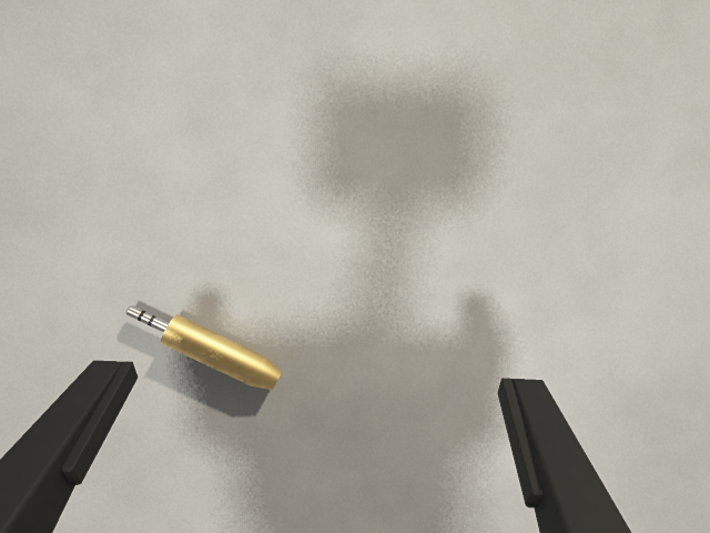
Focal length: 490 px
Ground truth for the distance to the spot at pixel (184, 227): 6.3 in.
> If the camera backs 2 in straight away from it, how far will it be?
8.3 in.
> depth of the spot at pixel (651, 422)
~7 in.
